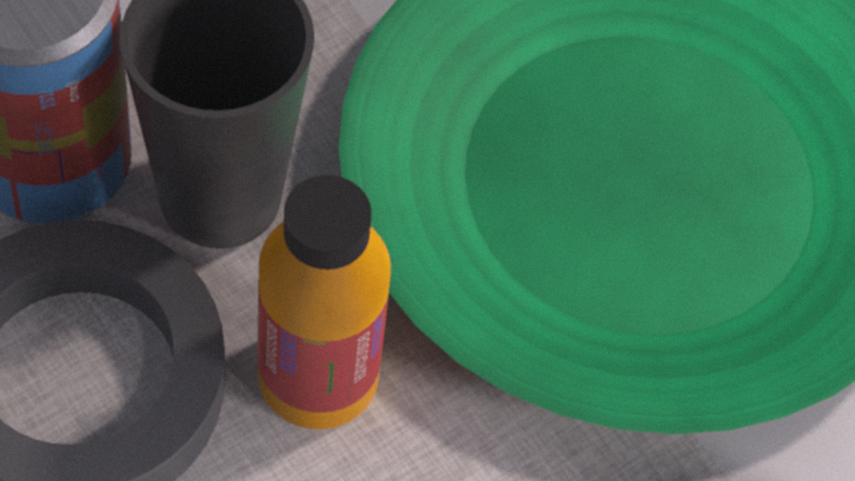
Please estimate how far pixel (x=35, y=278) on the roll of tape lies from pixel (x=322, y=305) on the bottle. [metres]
Approx. 0.141 m
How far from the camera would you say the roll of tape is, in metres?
Approx. 0.864 m
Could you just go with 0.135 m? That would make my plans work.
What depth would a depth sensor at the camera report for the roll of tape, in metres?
Approx. 0.864 m
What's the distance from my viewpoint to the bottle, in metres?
Approx. 0.774 m
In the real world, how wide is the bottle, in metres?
Approx. 0.045 m
